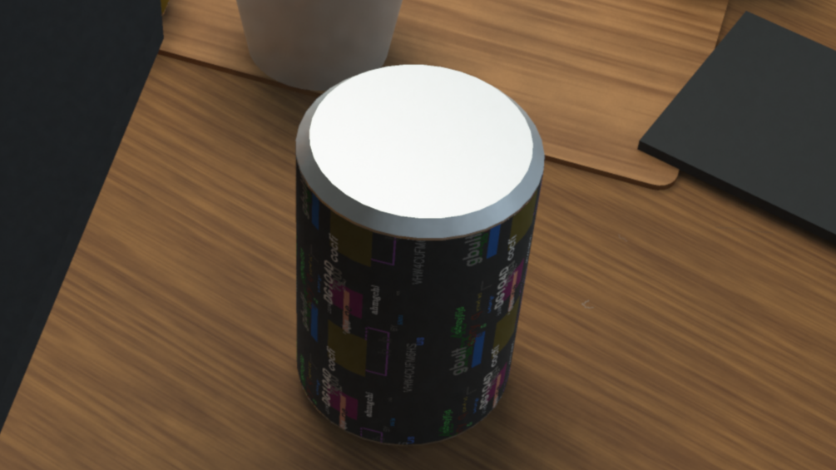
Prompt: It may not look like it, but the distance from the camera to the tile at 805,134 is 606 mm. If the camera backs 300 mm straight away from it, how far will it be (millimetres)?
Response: 906 mm.

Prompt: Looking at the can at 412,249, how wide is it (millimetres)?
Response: About 70 mm.

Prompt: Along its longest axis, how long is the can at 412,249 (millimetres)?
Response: About 124 mm.

